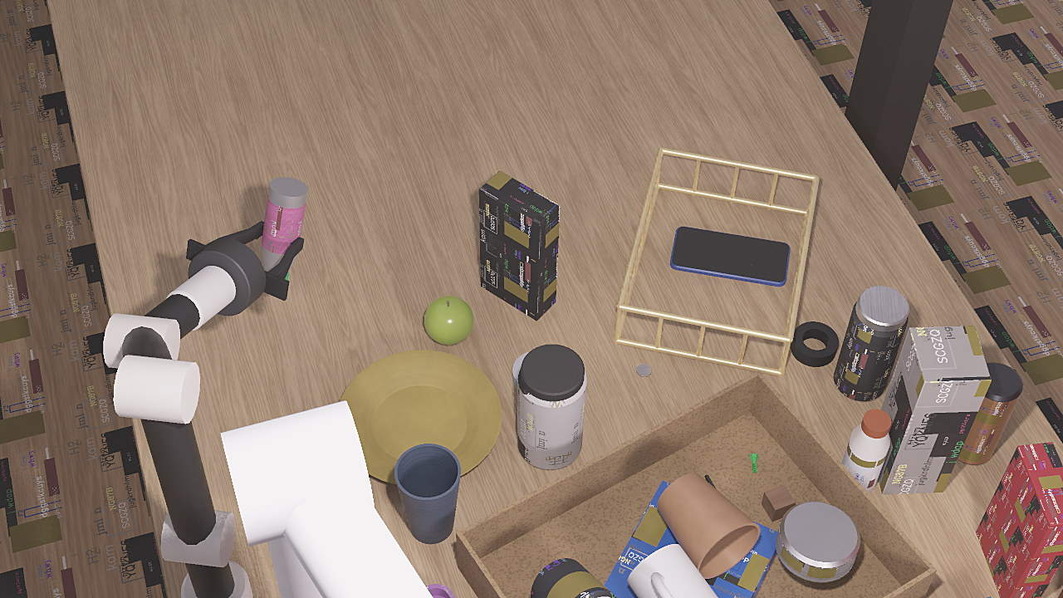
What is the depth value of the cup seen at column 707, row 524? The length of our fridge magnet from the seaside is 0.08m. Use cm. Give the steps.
Actual size ≈ 11.2 cm
Edges: (676, 479), (738, 561)
Apparent size = √((738 - 676)² + (561 - 479)²) = 103 px
Focal length ≈ 1480 px
Depth = focal length × actual size / apparent size = 1480 × 11.2 / 103 = 160.9 cm
